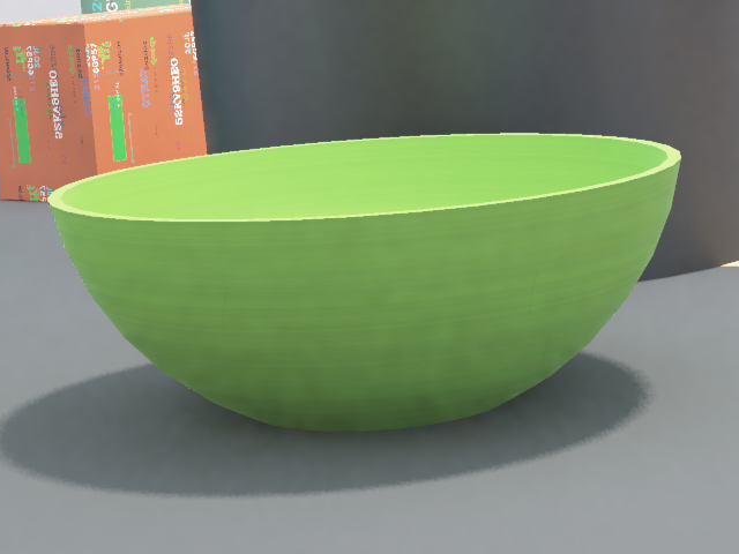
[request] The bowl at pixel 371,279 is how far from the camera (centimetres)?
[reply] 42
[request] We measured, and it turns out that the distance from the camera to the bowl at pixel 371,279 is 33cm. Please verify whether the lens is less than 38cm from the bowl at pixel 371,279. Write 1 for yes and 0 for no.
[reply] 1
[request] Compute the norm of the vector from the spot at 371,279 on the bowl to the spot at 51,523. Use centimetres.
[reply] 6
